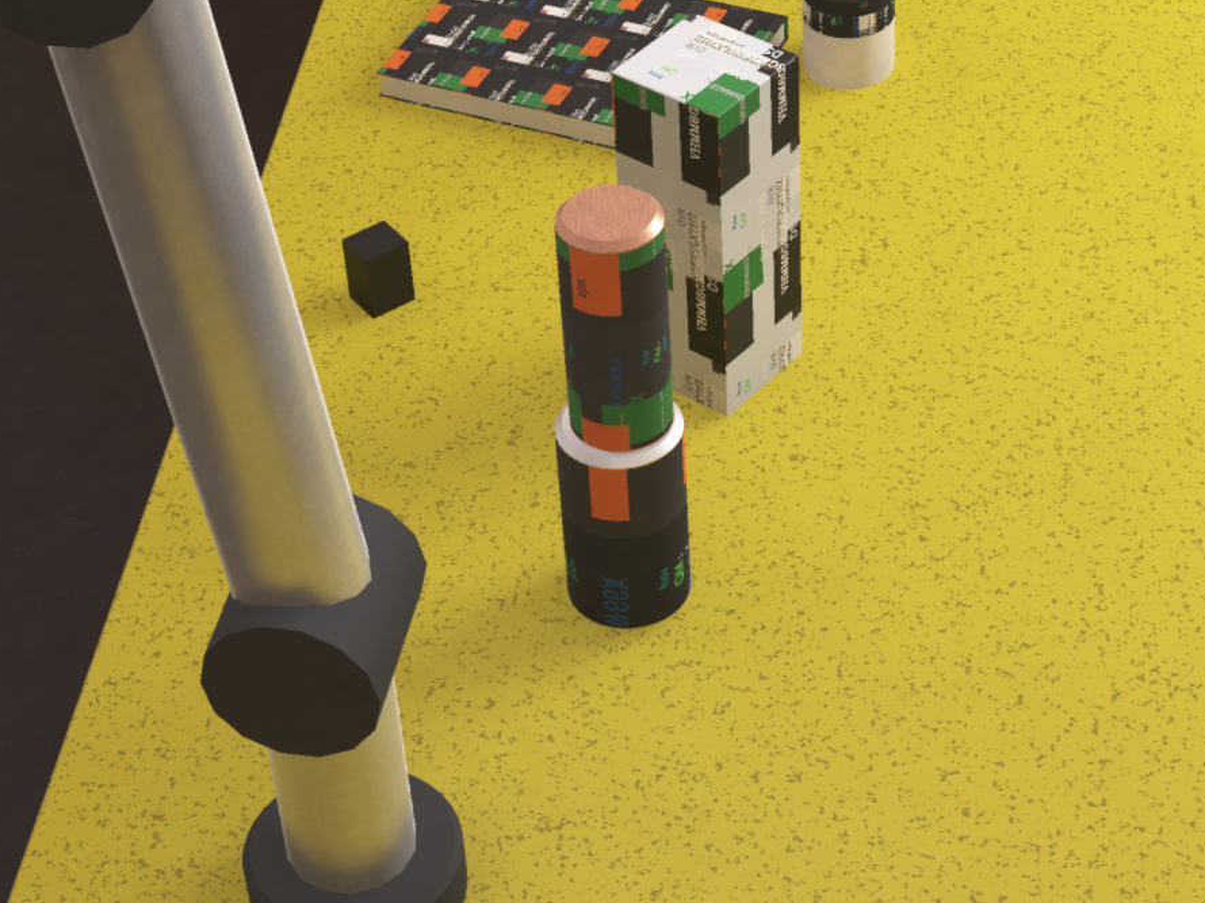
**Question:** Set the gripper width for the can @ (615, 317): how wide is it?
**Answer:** ~5 centimetres

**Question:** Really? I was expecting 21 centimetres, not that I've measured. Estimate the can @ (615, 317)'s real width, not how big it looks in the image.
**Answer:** ~5 centimetres

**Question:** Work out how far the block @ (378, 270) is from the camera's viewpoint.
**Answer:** ~174 centimetres

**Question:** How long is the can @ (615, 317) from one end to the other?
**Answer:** ~14 centimetres

